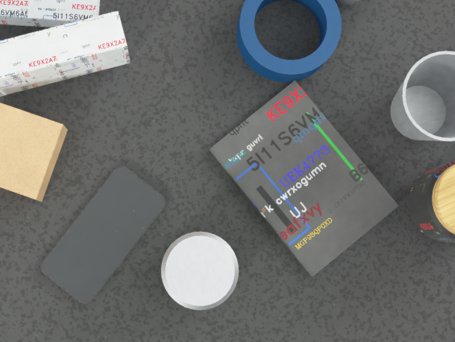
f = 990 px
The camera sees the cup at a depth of 42 inches.
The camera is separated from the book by 41.2 inches.
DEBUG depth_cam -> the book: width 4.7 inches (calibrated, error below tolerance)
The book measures 4.7 inches across.
